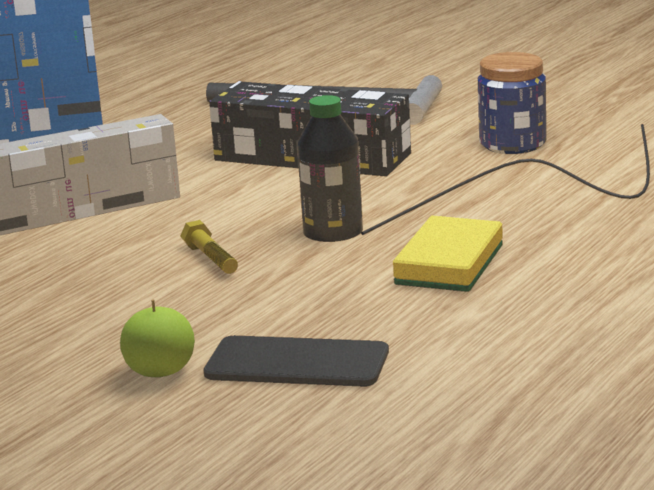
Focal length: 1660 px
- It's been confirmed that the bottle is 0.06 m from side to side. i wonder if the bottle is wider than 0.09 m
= nope
